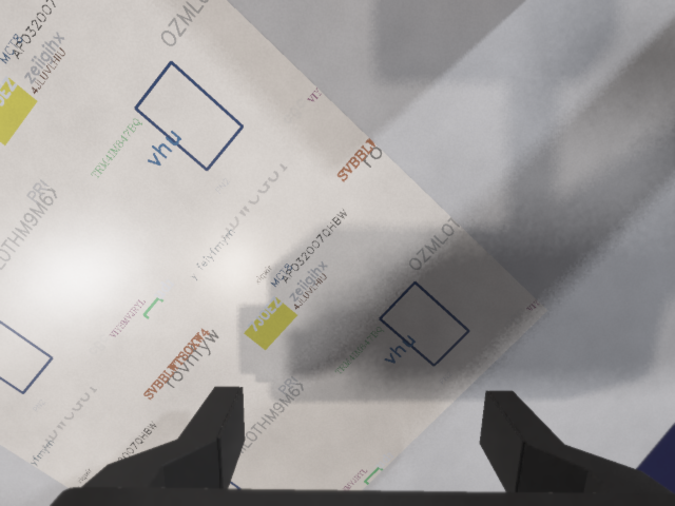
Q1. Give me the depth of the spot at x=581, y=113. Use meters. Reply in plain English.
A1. Maybe 0.14 m.

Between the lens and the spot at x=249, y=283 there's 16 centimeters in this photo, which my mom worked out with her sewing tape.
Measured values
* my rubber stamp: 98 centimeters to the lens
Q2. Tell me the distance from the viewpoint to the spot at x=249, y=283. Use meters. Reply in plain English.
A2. It's 0.16 m away.

